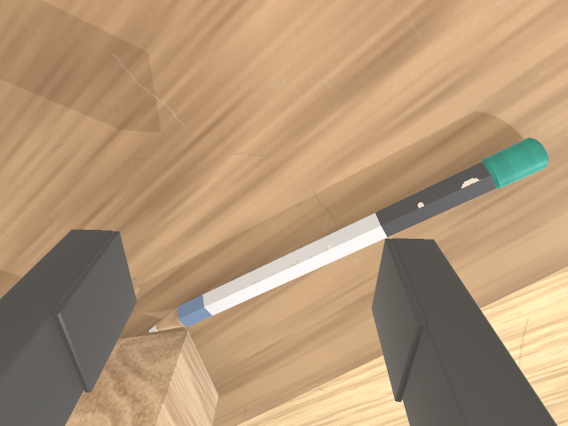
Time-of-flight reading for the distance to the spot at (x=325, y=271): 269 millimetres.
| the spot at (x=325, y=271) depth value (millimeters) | 269 |
